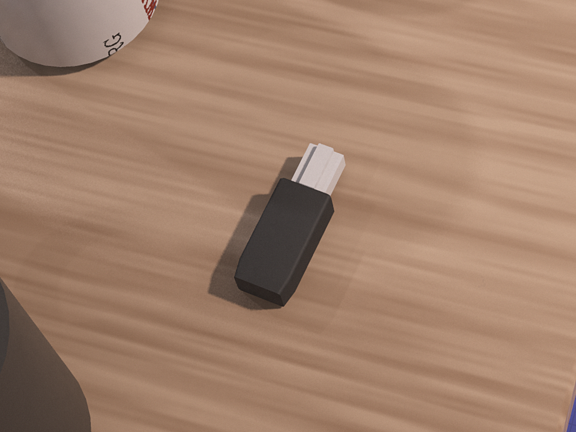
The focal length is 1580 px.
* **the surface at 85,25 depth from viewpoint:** 19.6in
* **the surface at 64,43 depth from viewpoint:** 19.9in
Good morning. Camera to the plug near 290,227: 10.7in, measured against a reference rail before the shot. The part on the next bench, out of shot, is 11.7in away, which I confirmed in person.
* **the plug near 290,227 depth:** 10.7in
